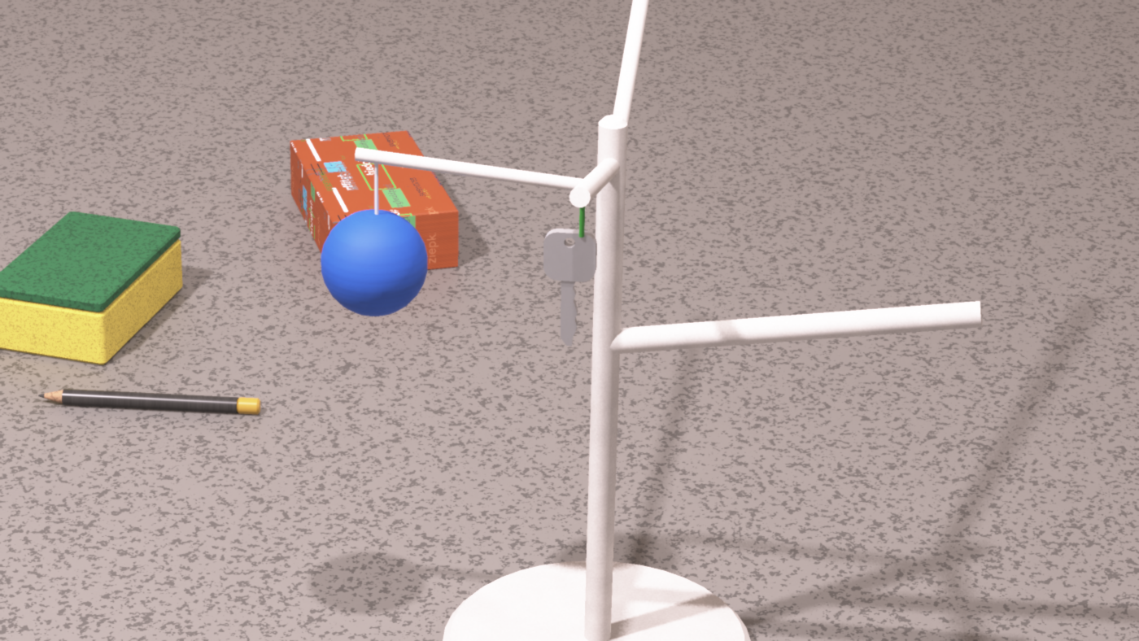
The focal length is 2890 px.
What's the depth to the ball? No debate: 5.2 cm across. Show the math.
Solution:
Physical span ≈ 5.2 cm, as given
Opposite edges: (321, 263), (427, 263)
Span in pixels = 427 − 321 = 106 px
Distance from the camera = focal length × physical span / span in pixels = 2890 × 5.2 / 106 = 141.8 cm
